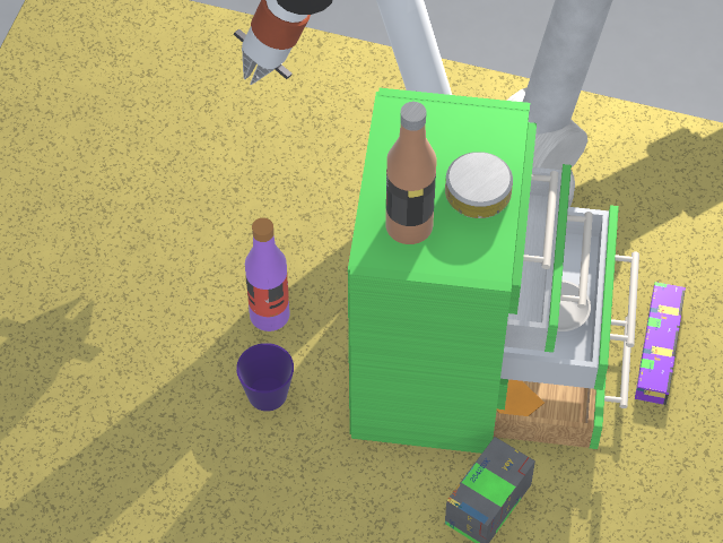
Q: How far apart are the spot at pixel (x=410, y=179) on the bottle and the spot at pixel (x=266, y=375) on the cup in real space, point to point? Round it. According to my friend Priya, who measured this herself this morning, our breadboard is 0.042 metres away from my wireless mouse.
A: approximately 0.6 metres
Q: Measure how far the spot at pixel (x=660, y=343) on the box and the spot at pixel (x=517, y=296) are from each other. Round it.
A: approximately 0.5 metres
